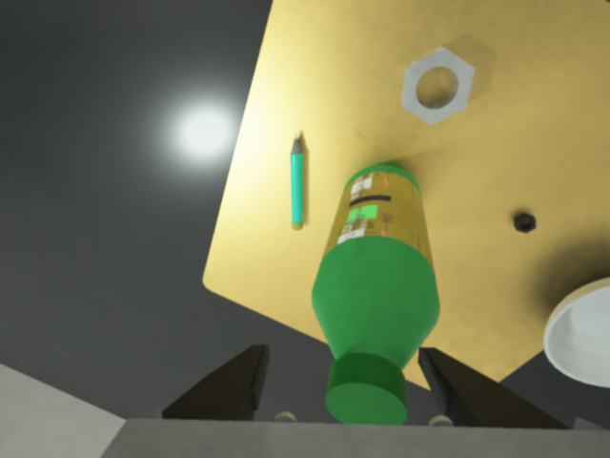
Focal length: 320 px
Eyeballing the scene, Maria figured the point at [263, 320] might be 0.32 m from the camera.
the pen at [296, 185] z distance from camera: 0.266 m
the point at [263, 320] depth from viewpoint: 0.376 m
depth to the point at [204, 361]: 0.448 m
